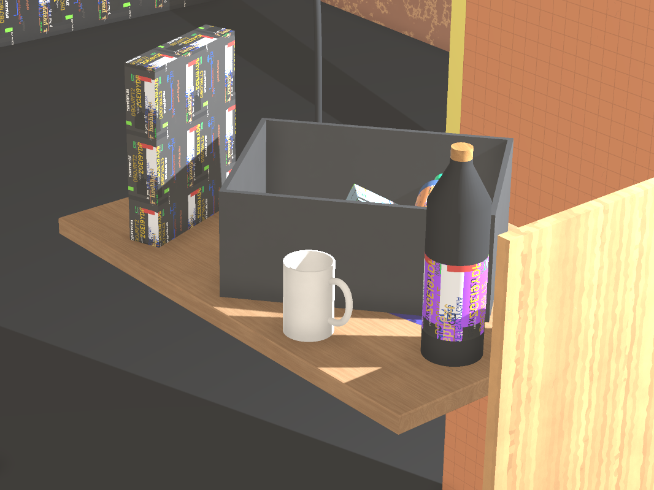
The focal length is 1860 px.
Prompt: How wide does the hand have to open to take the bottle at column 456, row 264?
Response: 0.09 m

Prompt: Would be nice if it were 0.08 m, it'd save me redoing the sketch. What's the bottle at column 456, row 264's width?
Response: 0.09 m

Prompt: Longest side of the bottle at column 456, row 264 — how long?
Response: 0.32 m

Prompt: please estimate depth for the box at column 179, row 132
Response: 2.87 m

